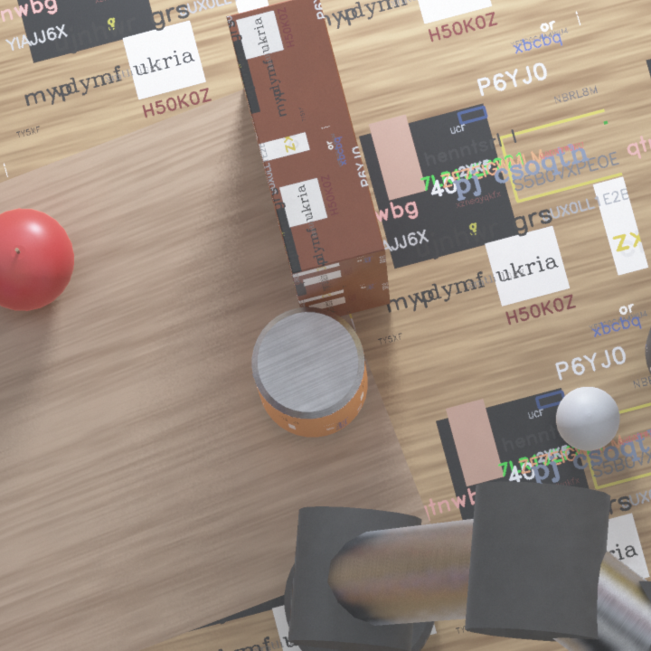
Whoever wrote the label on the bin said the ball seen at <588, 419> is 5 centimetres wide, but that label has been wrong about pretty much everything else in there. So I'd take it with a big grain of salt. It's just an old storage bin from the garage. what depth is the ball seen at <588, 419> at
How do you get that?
Real span ≈ 4.2 cm
Edge pixels: (556, 418), (618, 418)
Span in pixels = 618 − 556 = 62 px
Focal length ≈ 4290 px
Depth = focal length × real span ÷ span in pixels = 4290 × 4.2 ÷ 62 = 290.6 cm
